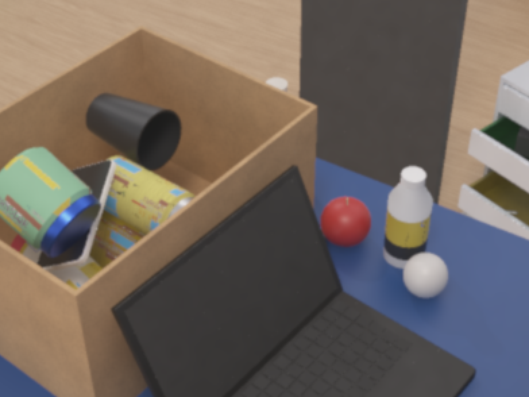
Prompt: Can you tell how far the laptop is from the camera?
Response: 116.2 centimetres.

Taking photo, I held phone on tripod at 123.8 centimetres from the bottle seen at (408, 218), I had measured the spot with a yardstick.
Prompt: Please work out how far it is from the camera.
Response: 123.8 centimetres.

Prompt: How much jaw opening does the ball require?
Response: 5.4 centimetres.

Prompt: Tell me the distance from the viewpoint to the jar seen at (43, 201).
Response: 103.7 centimetres.

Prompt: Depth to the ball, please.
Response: 122 centimetres.

